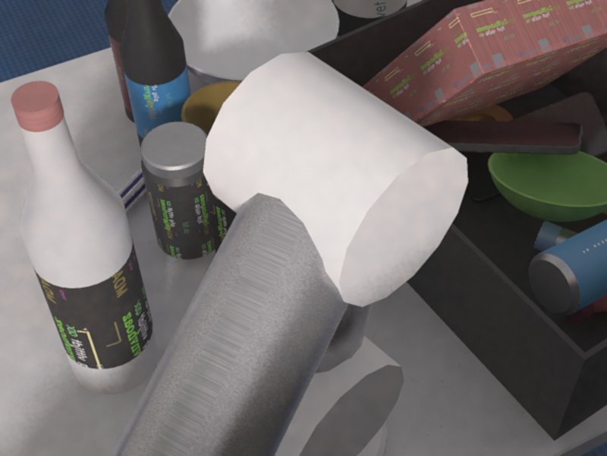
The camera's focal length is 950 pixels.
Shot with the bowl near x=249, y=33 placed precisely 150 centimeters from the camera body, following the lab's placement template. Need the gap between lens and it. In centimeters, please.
150 centimeters
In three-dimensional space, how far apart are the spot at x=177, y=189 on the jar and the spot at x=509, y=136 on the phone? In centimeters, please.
~41.1 centimeters
